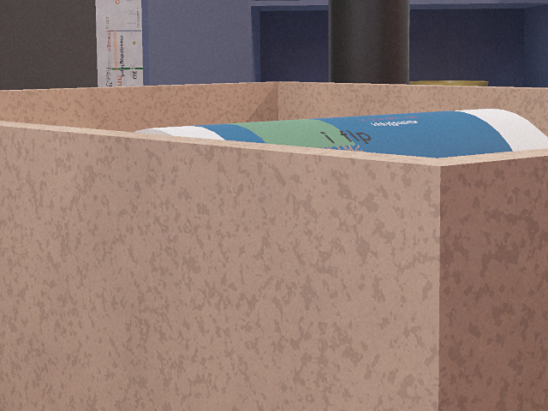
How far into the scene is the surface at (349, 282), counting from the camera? 21.4 cm
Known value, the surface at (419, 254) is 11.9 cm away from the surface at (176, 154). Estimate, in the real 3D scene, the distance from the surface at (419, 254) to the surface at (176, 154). 11.9 cm
